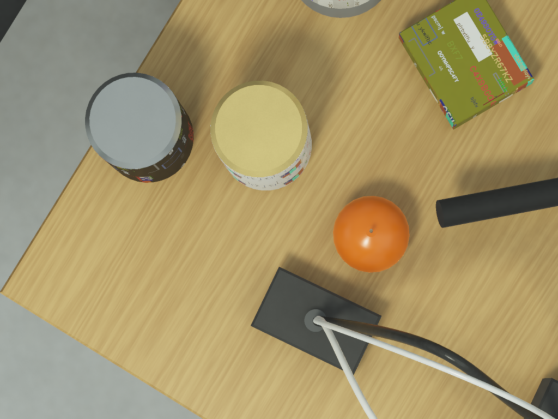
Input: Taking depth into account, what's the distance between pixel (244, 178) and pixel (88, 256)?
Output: 0.16 m.
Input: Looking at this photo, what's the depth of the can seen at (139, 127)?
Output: 1.5 m.
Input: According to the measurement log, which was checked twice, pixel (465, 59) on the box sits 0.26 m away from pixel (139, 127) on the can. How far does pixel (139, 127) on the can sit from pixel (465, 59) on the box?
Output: 0.26 m.
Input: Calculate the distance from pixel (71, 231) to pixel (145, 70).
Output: 0.14 m.
